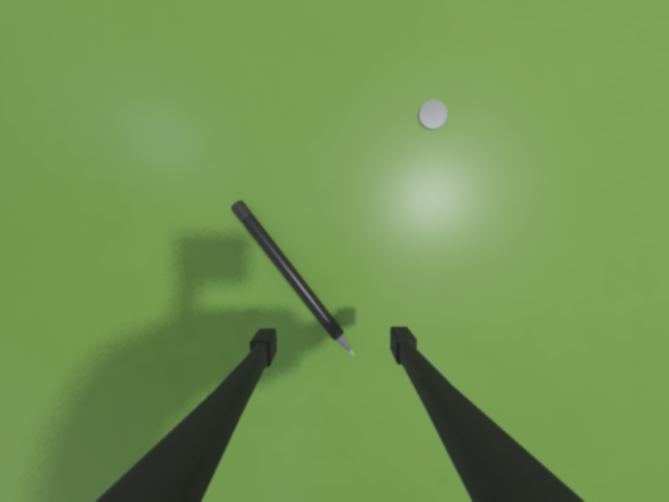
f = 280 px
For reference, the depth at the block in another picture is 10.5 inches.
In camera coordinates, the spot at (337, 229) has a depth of 8.3 inches.
